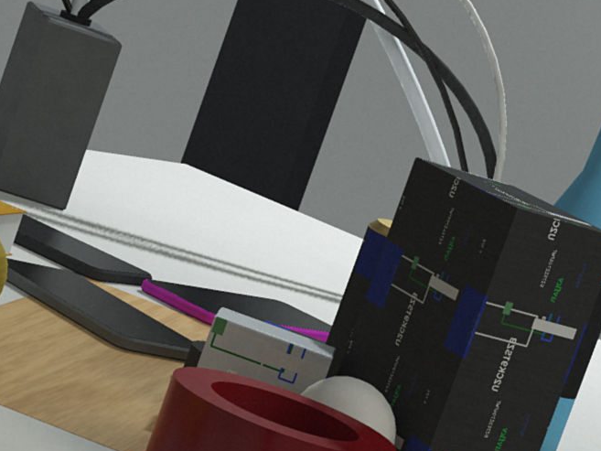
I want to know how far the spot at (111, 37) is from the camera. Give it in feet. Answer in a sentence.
I'd estimate 6.9 ft.
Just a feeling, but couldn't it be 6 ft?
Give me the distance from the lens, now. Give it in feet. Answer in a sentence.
The camera is 6.9 ft from the spot at (111, 37).
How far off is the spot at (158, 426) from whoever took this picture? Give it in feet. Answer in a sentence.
That's 4.5 ft.
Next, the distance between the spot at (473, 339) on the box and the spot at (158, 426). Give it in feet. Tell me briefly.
Around 0.6 ft.
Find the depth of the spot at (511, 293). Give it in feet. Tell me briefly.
Depth: 4.8 ft.
